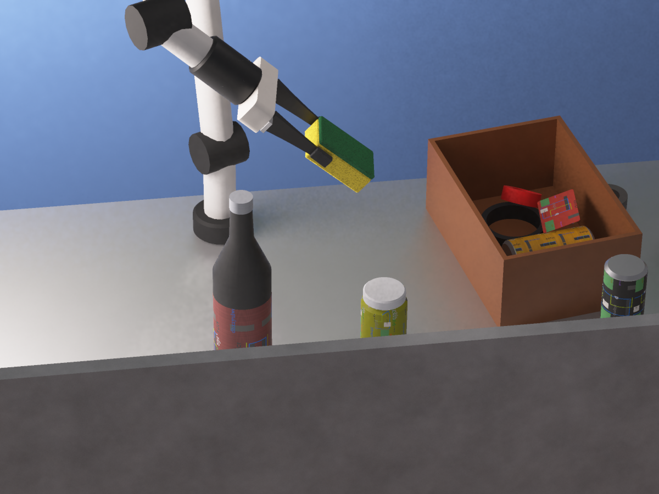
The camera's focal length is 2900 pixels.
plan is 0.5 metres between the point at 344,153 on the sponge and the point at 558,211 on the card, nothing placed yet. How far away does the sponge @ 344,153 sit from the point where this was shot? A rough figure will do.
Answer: 3.7 metres.
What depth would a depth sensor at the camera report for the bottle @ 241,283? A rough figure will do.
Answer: 3.7 metres.
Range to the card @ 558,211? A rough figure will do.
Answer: 4 metres.
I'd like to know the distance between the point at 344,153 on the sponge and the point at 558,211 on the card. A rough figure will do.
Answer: 0.4 metres.
